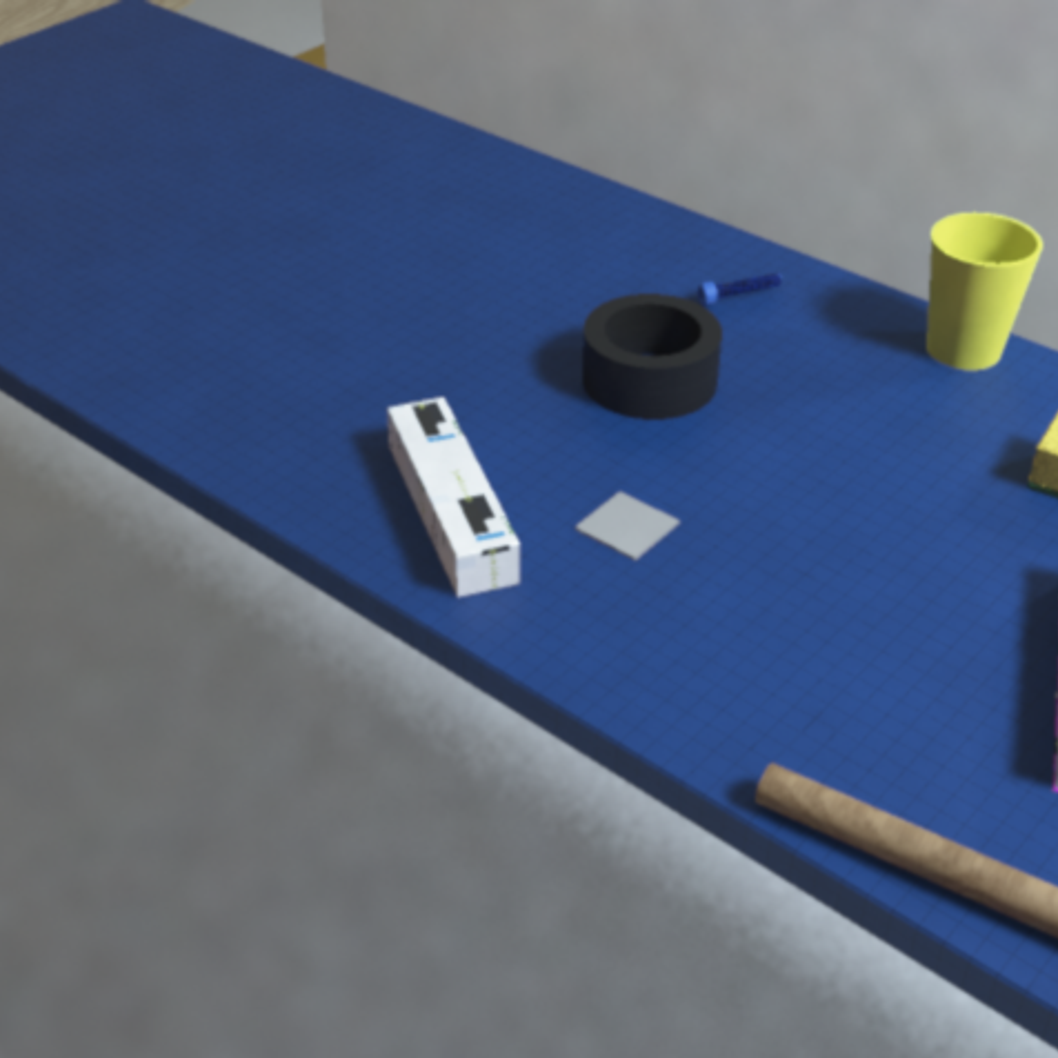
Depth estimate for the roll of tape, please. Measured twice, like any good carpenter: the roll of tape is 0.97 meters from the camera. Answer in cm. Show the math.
Depth ~ 97.0 cm (as stated)
Answer: 97.0 cm
